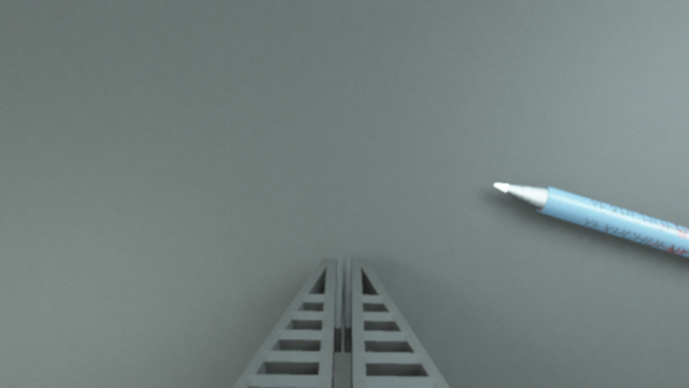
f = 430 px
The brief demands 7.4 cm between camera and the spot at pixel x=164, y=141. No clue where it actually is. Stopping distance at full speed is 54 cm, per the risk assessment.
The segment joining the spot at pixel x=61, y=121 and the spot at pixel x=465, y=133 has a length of 15.1 cm.
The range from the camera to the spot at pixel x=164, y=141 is 16.1 cm.
